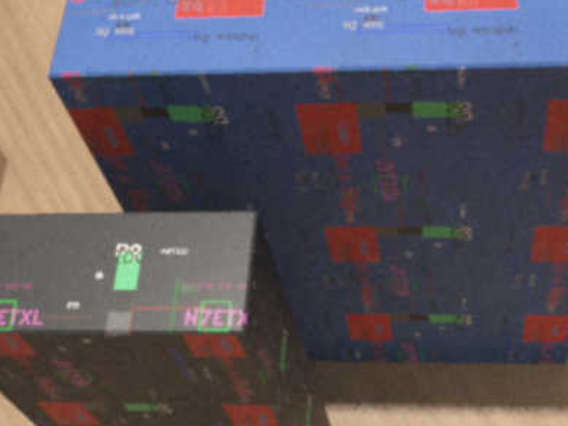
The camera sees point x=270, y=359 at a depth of 0.3 m.
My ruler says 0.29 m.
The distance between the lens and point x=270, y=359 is 0.29 m.
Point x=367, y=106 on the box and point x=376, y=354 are 0.17 m apart.
